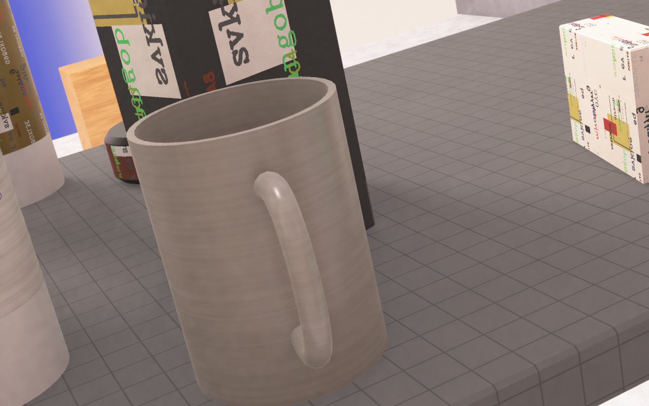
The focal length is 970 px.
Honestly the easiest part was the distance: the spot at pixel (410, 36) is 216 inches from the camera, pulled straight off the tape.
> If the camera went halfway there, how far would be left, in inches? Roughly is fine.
108 inches.
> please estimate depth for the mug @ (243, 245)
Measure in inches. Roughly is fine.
14 inches.
